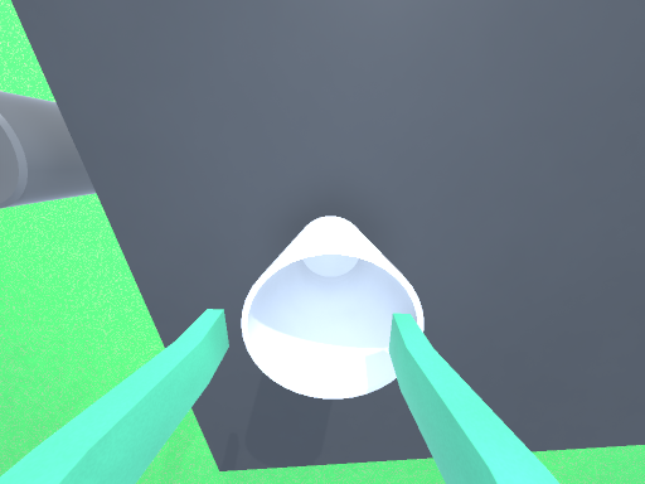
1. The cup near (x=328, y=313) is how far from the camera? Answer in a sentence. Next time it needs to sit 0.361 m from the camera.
The cup near (x=328, y=313) has a depth from the camera of 0.18 m.
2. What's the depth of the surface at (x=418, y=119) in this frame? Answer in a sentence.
The surface at (x=418, y=119) is at a depth of 0.182 m.
